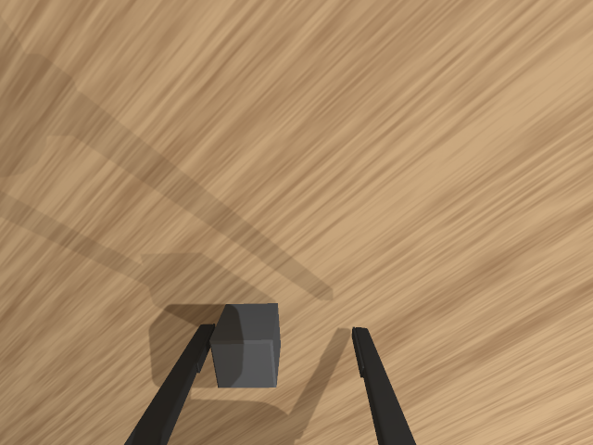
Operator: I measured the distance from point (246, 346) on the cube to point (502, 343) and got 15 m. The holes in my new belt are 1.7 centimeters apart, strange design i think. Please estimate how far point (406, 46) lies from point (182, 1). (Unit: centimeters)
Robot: 9.1 centimeters.
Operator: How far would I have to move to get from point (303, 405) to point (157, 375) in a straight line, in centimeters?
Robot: 9.7 centimeters.
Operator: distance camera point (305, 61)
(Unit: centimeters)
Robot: 10.8 centimeters.
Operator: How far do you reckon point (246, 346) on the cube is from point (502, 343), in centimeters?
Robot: I think there's been a mix-up: it looks like 15 centimeters, not 15 m.
